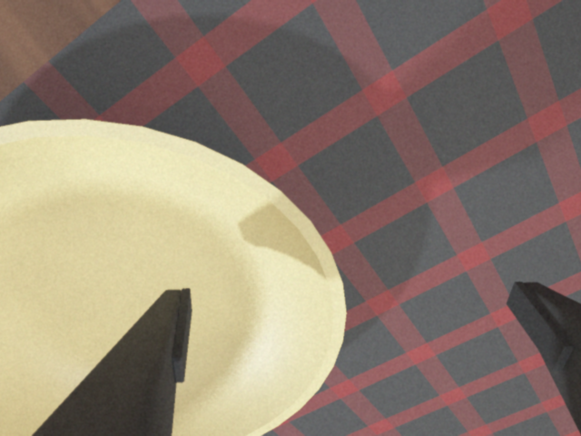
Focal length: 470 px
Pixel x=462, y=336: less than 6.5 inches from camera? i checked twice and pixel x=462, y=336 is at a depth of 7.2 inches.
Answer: No.
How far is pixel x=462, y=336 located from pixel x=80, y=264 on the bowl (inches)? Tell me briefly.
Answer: Straight-line distance, pixel x=80, y=264 on the bowl to pixel x=462, y=336: 5.5 inches.
